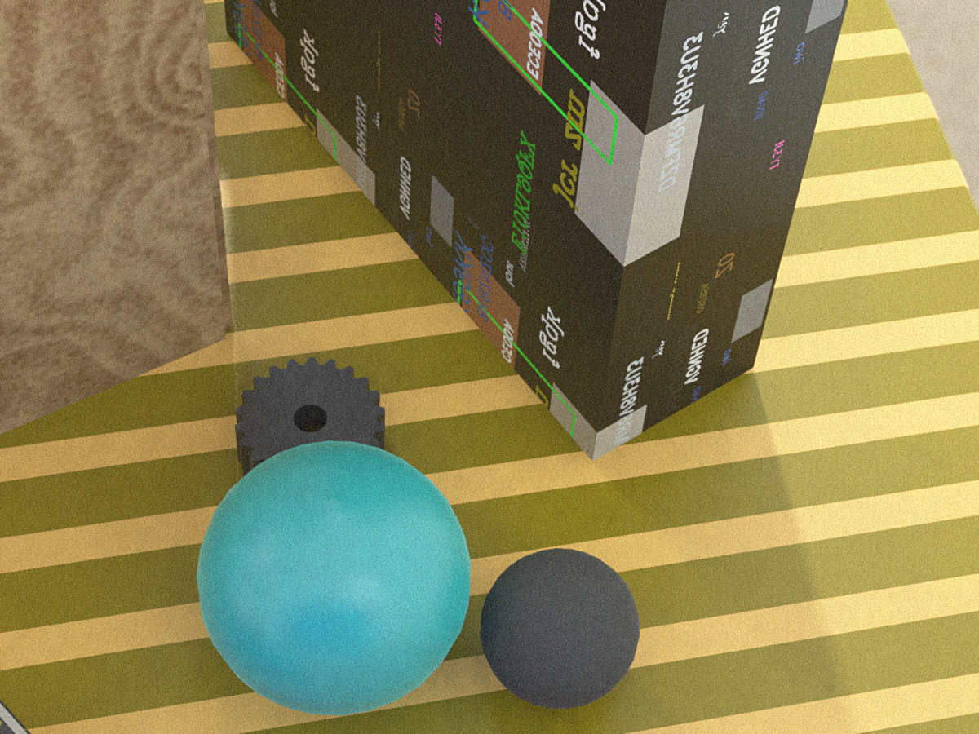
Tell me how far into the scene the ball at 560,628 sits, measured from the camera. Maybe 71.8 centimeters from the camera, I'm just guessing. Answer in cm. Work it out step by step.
Real span ~ 3.9 cm
Edge pixels: (480, 628), (639, 628)
Span in pixels = 639 - 480 = 159 px
Focal length ~ 2100 px
Depth = focal length * real span / span in pixels = 2100 * 3.9 / 159 = 51.5 cm
